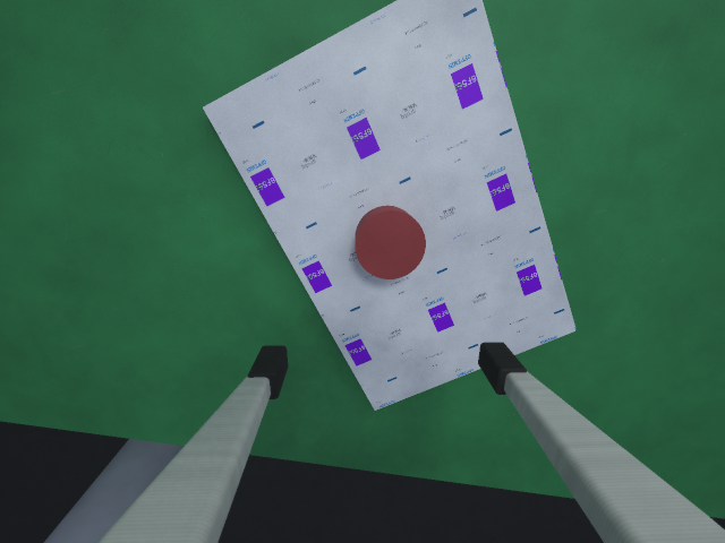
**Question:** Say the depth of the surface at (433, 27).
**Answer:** approx. 15.6 cm

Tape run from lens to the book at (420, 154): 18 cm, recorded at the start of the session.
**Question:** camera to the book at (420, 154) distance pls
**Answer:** 18 cm

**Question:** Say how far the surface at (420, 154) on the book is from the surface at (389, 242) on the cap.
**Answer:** approx. 5.4 cm

